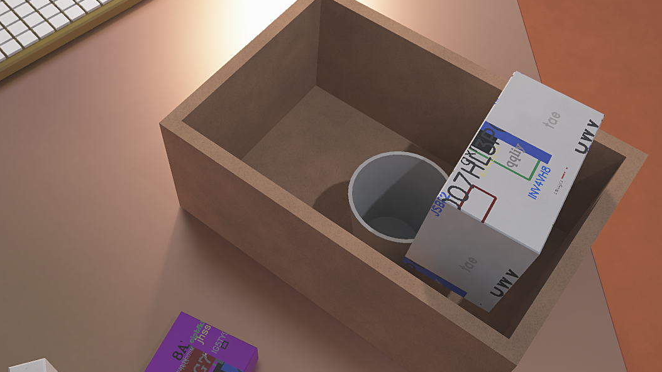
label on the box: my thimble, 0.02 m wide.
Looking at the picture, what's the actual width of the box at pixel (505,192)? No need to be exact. The box at pixel (505,192) measures 0.07 m across.
